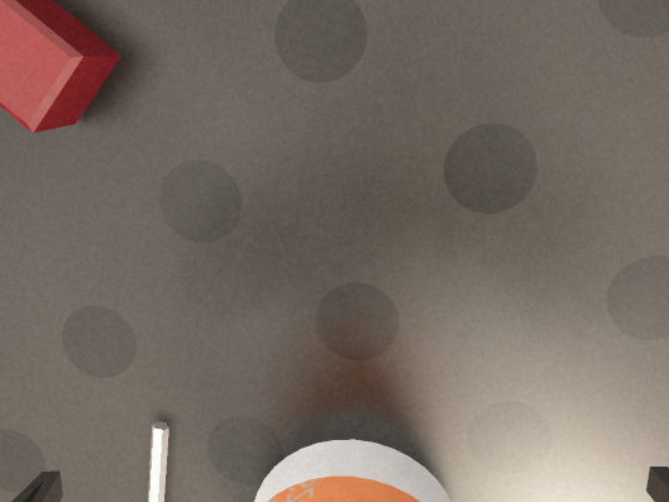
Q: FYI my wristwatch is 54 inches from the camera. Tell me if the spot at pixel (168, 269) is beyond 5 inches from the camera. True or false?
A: true
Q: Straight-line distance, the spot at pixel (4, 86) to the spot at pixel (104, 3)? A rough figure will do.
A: Looks like 1 inch.
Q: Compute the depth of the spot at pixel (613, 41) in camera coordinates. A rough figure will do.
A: The depth is 5 inches.
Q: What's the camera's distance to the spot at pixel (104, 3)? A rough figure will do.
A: Close to 6 inches.
